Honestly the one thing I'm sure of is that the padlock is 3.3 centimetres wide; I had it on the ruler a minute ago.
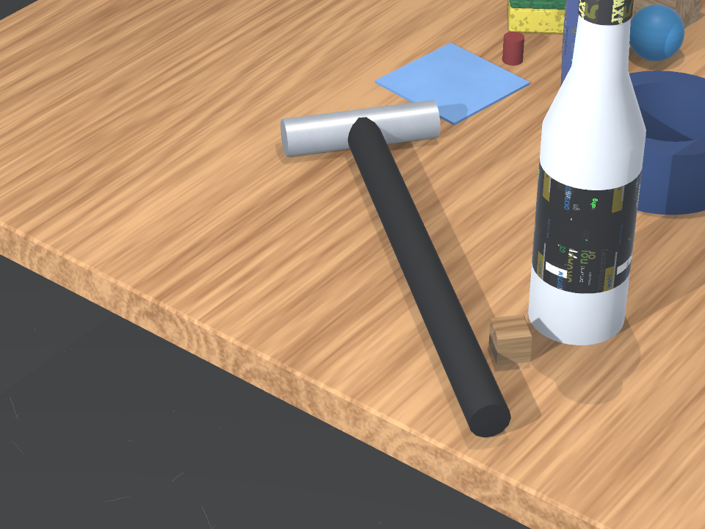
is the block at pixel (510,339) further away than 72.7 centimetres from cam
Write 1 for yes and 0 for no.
1
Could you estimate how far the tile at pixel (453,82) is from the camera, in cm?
134.6
